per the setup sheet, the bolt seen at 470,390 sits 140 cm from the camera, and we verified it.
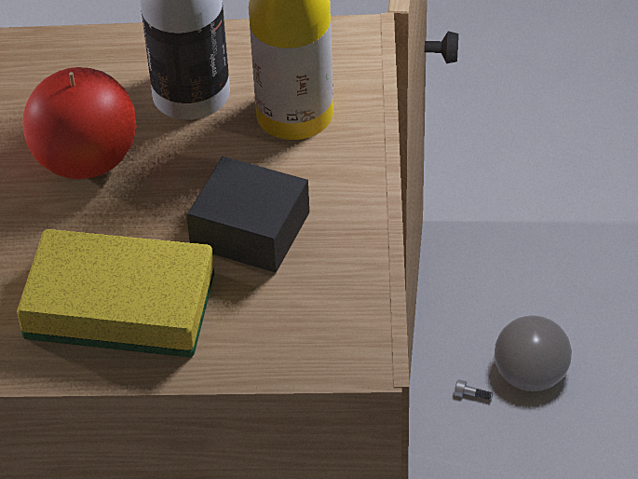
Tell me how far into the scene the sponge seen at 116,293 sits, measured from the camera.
92.9 cm
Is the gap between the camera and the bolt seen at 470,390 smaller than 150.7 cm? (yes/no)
yes
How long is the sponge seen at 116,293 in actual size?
8.9 cm
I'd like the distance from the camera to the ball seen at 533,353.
136.6 cm
